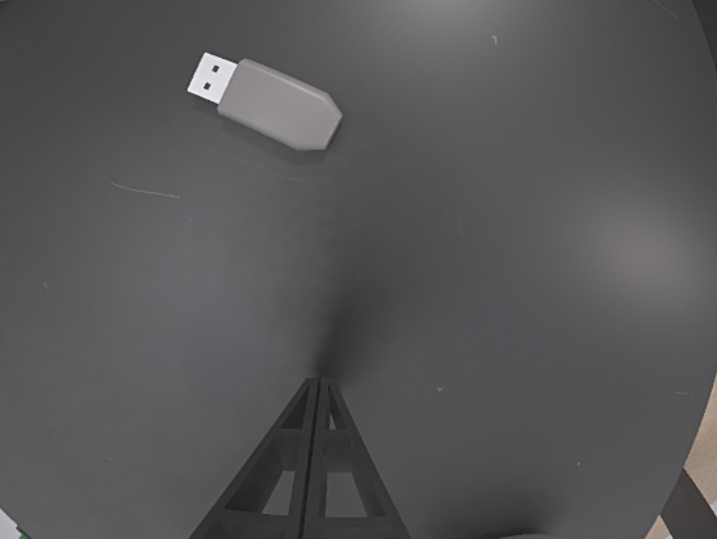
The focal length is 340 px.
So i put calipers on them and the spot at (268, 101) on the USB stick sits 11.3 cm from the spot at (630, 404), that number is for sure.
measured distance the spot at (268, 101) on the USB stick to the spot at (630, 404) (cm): 11.3
